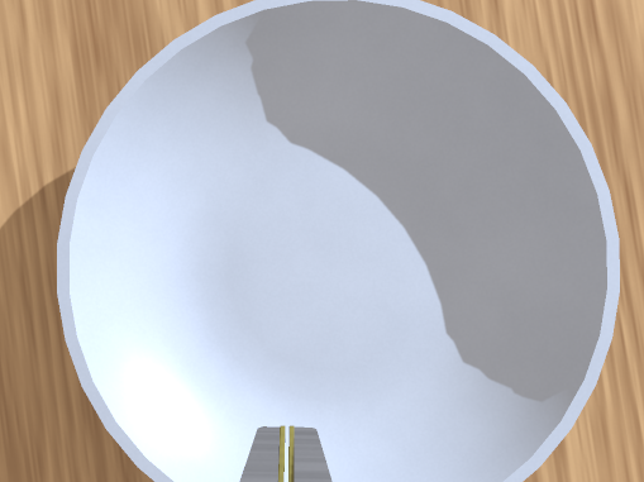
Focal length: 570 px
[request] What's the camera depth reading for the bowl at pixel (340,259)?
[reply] Roughly 15.5 cm.
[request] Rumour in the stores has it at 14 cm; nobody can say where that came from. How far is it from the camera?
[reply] Roughly 15.5 cm.
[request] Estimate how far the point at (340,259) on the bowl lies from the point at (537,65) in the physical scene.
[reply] Roughly 7.8 cm.
